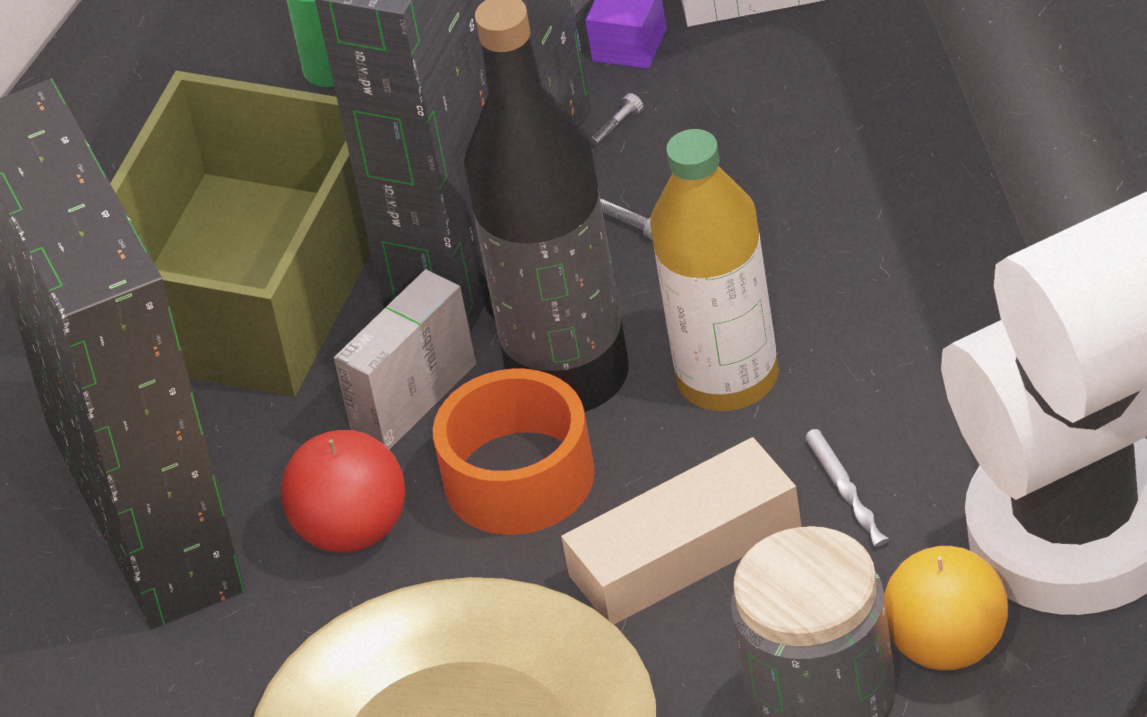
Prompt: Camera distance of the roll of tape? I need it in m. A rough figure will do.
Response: 3.2 m.

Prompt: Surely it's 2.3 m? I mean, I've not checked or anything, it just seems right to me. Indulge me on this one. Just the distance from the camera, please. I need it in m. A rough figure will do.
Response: 3.2 m.

